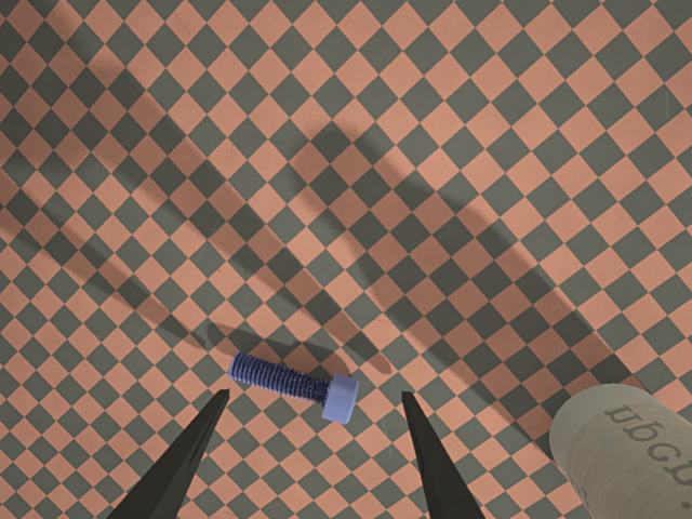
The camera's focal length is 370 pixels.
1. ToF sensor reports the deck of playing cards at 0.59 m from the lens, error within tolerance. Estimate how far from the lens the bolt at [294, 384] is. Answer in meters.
The bolt at [294, 384] sits about 0.151 m away.
